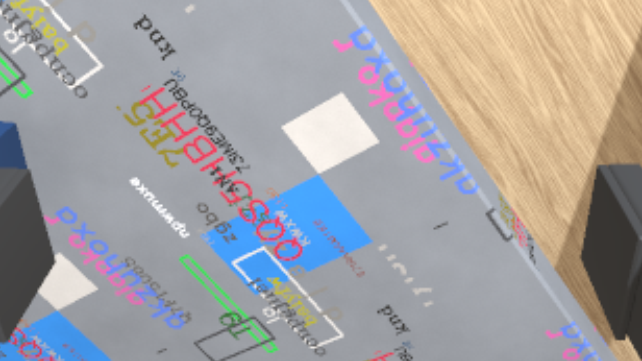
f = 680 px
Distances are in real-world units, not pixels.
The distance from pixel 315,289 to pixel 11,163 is 17.4 cm.
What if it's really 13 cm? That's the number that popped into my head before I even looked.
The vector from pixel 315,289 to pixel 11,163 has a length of 17.4 cm.
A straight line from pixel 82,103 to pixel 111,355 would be 18.6 cm long.
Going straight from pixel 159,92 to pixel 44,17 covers 6.3 cm.
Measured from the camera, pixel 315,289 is 39.1 cm away.
